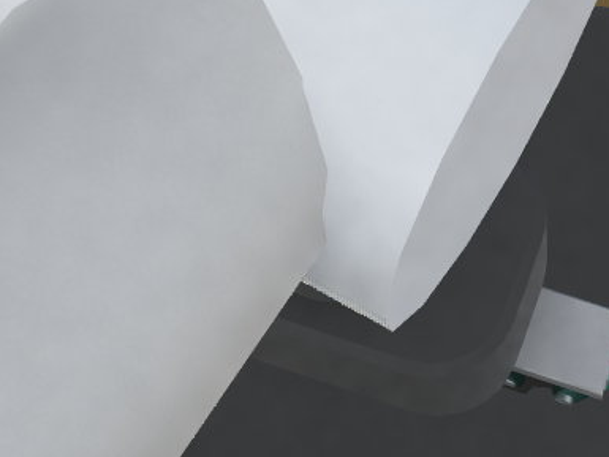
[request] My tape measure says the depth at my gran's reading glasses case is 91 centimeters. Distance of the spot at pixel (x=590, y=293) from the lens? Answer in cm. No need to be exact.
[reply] 75 centimeters
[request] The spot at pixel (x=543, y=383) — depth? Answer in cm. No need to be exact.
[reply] 63 centimeters
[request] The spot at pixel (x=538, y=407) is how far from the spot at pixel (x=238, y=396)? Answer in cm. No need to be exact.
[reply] 9 centimeters
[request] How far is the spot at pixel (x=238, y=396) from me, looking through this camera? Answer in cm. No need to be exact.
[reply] 74 centimeters
